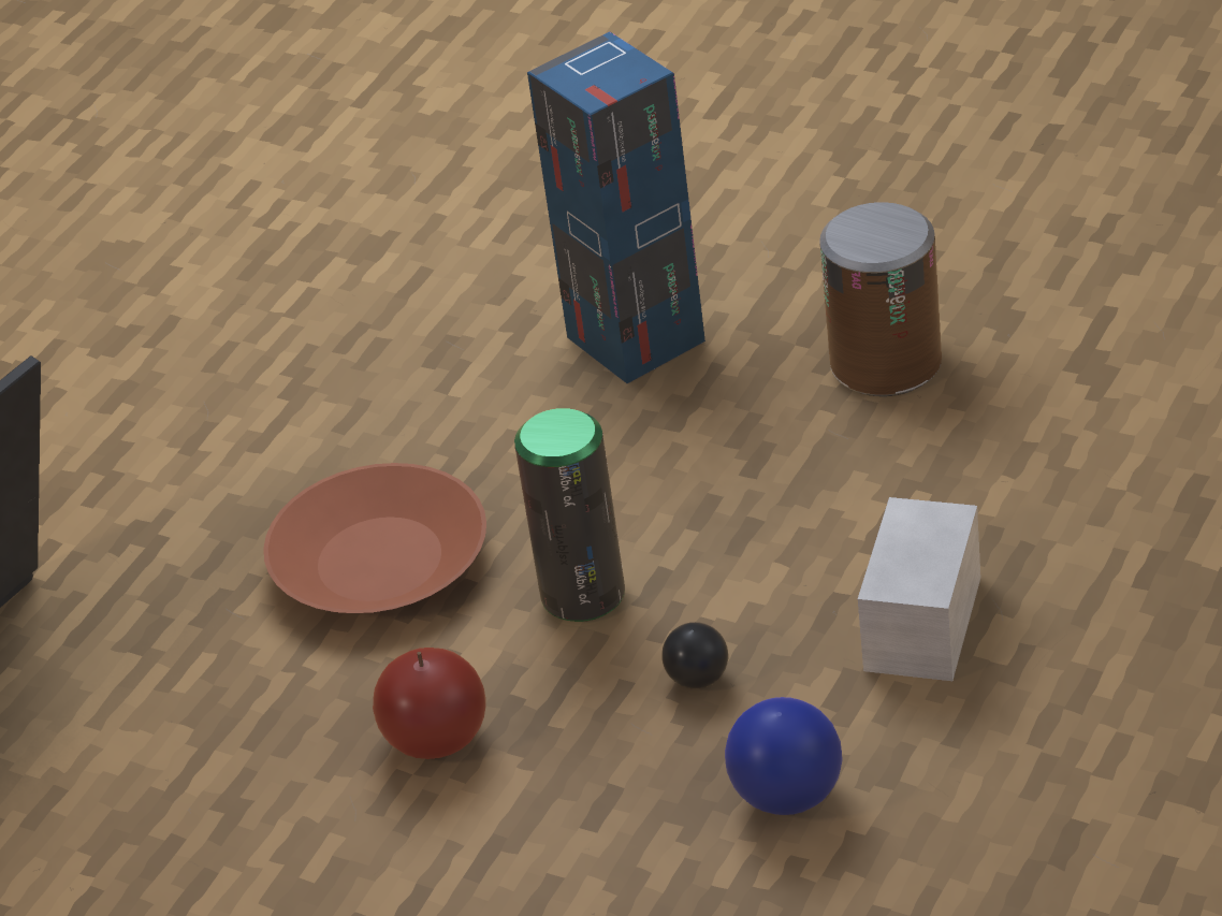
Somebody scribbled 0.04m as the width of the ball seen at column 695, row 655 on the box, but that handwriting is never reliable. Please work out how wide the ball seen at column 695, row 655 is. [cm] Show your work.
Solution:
Distance ≈ 188.3 cm
Endpoints: (671, 678), (718, 632)
Size in the image = √((718 - 671)² + (678 - 632)²) = 66 px
Focal length ≈ 3170 px
Physical size = distance · size in the image / focal length = 188.3 · 66 / 3170 = 3.9 cm
